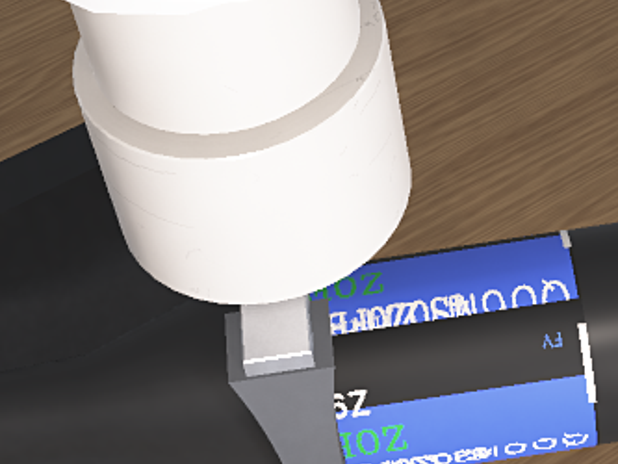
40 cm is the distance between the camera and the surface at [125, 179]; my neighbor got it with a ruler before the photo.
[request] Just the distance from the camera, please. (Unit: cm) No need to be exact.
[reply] 40 cm
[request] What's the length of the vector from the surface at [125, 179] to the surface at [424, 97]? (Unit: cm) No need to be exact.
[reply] 133 cm
